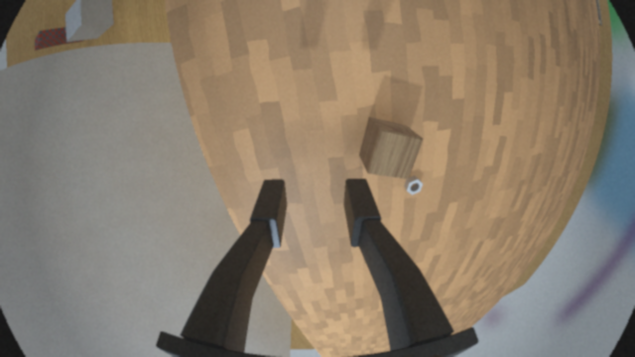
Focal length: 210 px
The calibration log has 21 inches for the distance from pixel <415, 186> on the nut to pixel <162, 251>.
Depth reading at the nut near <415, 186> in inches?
7.3 inches
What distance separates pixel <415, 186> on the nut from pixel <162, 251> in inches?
21 inches
